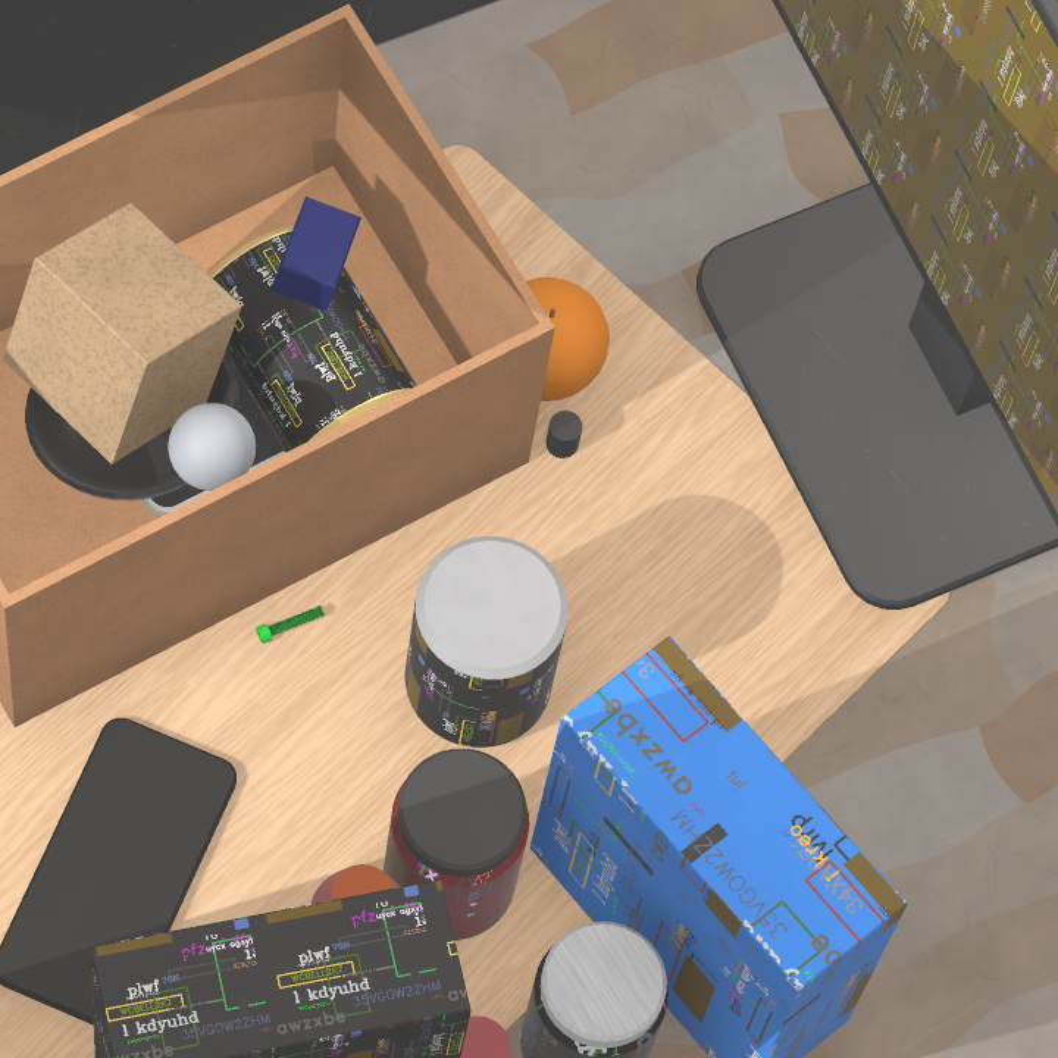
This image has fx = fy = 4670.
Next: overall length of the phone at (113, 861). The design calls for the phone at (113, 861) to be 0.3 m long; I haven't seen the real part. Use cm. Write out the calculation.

Depth: about 231.6 cm
Edge pixels: (52, 1007), (177, 741)
Size in the image = sqrt((177 - 52)^2 + (1007 - 741)^2) = 294 px
Actual size = depth * size in the image / focal length = 231.6 * 294 / 4670 = 14.6 cm
